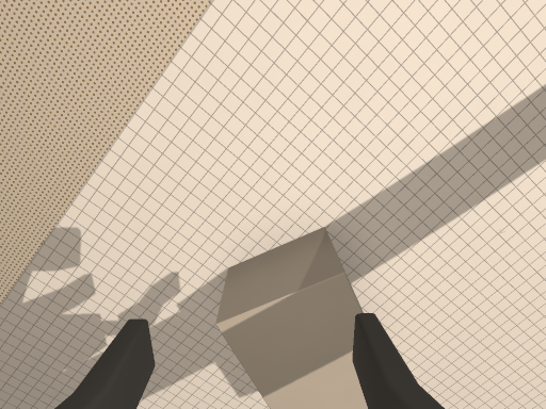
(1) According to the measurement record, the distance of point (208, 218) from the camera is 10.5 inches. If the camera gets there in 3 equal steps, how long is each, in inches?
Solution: 3.5 inches.
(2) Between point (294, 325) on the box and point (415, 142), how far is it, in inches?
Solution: About 6.5 inches.
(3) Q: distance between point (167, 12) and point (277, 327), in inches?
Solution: About 38.8 inches.
